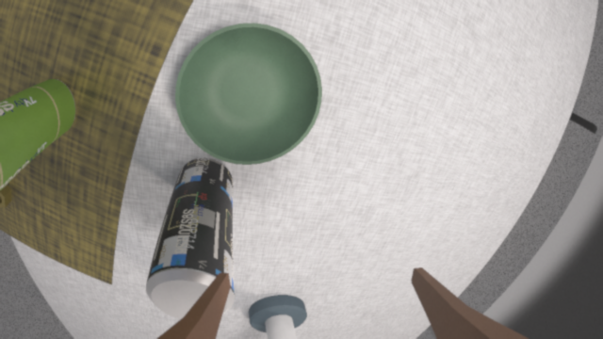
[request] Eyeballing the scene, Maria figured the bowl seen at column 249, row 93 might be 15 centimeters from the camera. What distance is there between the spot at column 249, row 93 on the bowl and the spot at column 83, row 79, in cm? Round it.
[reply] 15 centimeters
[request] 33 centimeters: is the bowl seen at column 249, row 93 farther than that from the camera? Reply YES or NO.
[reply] NO
